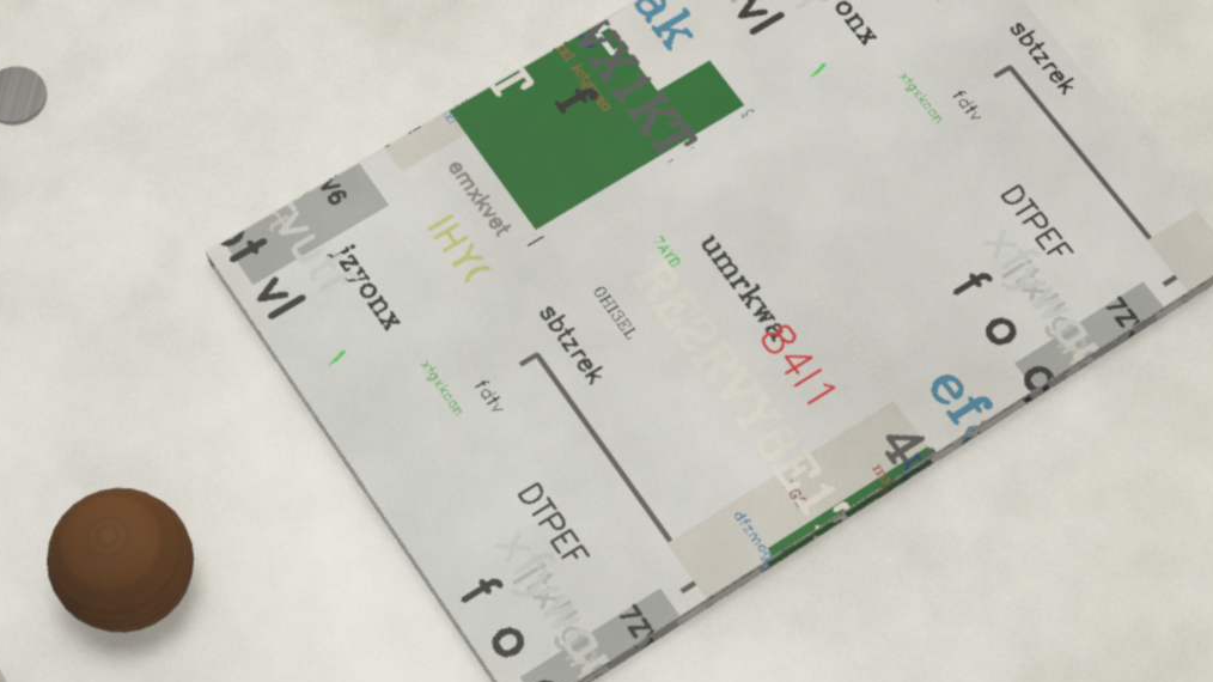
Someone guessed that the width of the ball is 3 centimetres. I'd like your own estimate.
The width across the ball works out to 3.9 centimetres.
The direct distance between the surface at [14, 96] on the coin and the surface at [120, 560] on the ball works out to 17.2 centimetres.
